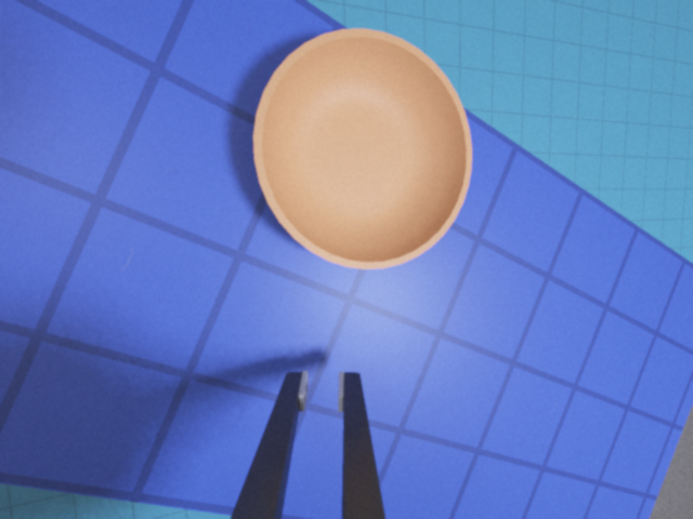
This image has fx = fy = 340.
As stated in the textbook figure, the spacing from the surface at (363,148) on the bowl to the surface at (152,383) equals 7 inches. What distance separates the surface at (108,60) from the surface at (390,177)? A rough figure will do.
6 inches
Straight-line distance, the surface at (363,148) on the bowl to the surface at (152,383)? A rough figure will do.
7 inches
